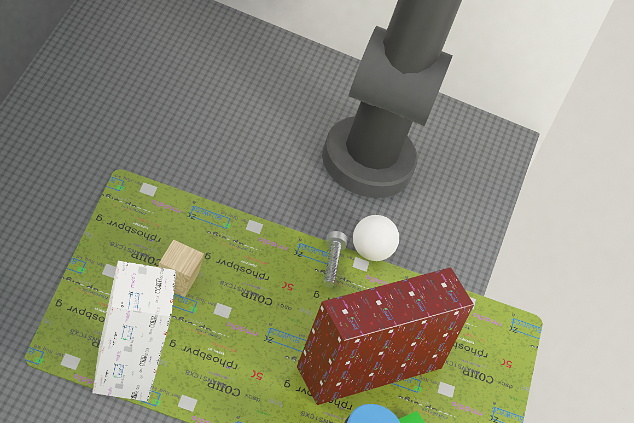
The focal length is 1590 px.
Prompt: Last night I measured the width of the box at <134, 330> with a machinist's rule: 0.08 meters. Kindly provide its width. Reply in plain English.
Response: From what you told me, 0.08 meters.

